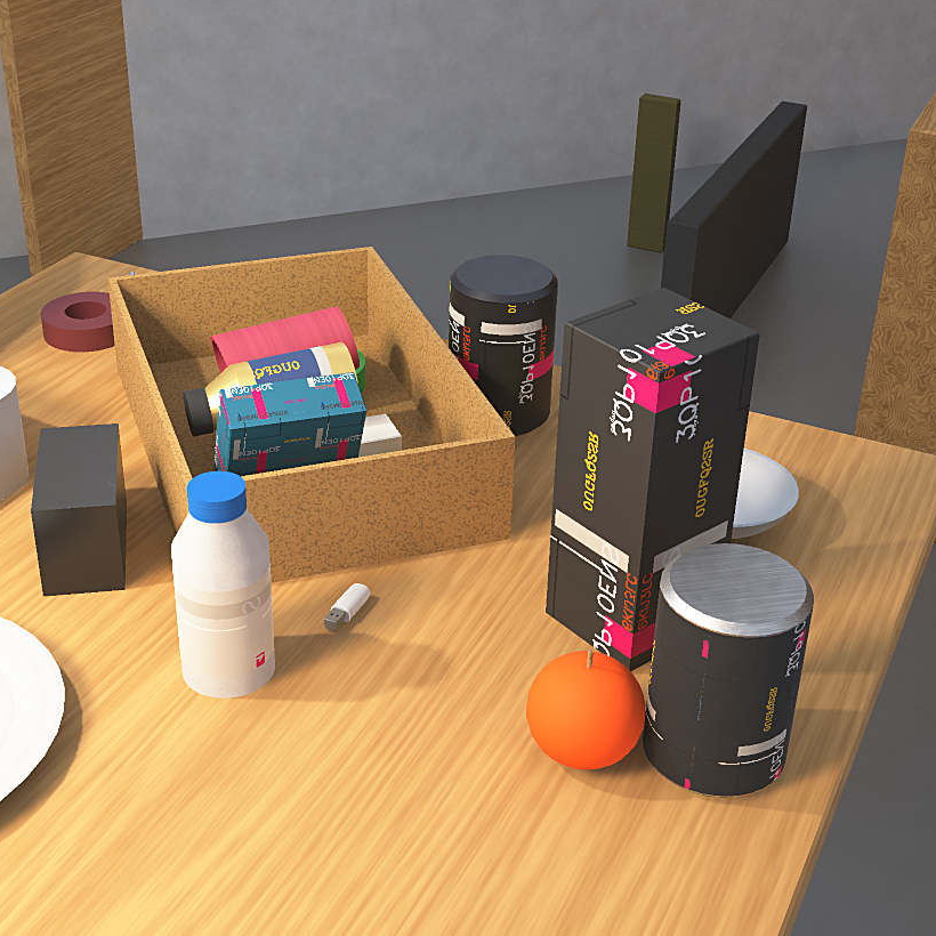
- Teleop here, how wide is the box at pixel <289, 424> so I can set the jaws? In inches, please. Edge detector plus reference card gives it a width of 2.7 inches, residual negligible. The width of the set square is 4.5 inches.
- Using the given value, 2.7 inches.
